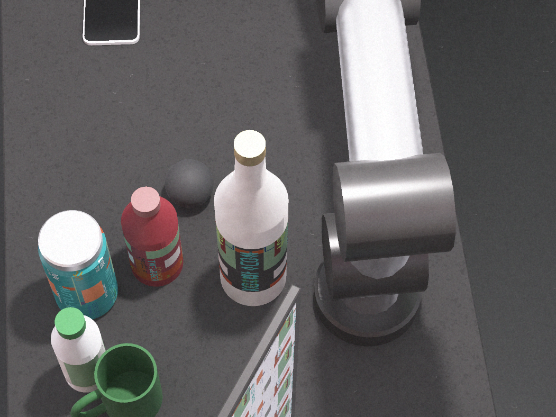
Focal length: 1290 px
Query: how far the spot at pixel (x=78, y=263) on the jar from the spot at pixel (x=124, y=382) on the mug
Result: Close to 16.5 cm.
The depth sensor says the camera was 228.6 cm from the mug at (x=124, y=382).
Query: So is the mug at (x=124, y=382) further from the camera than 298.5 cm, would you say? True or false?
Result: false
